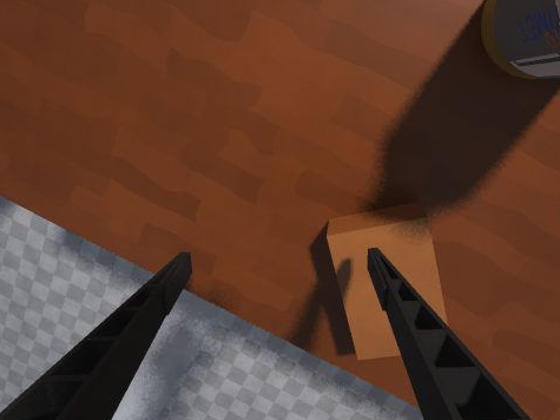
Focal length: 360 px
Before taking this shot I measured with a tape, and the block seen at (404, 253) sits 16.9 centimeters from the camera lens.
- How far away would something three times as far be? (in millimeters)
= 507
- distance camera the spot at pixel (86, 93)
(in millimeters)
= 200
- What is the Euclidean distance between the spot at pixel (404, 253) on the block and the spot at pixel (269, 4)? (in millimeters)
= 134
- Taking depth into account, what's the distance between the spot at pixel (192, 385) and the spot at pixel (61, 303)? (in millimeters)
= 439
